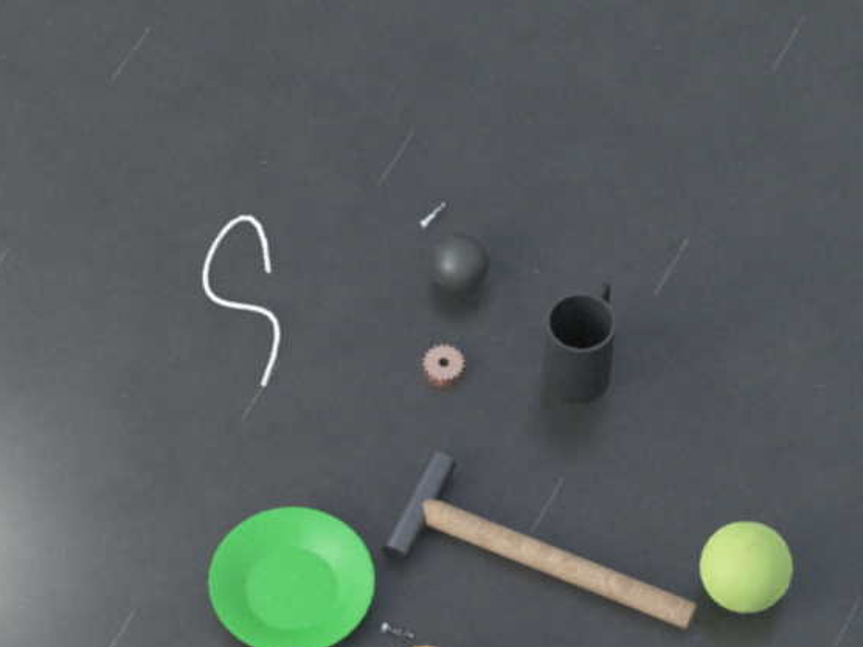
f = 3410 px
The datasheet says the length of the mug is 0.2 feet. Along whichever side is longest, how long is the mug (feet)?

0.2 feet

